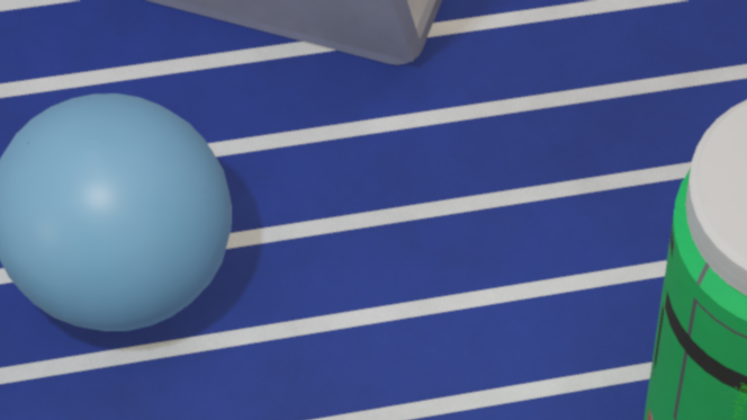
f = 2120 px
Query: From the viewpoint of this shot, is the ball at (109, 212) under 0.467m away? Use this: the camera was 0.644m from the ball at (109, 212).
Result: no
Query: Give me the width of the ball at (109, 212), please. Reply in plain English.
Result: 0.074m wide.
